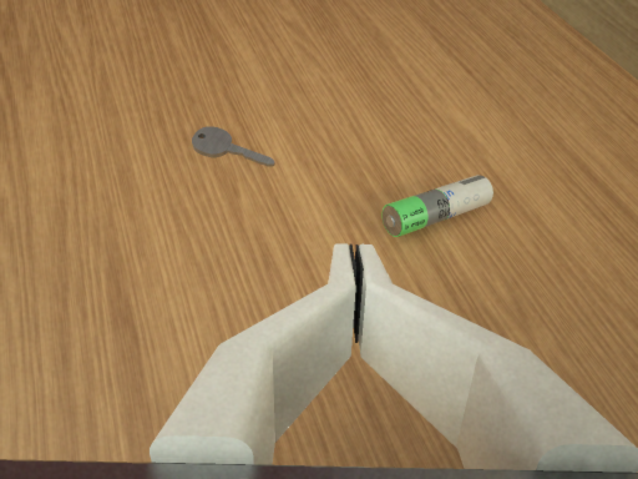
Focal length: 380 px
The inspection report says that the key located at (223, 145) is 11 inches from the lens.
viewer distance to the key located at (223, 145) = 11 inches
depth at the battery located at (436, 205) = 10.1 inches
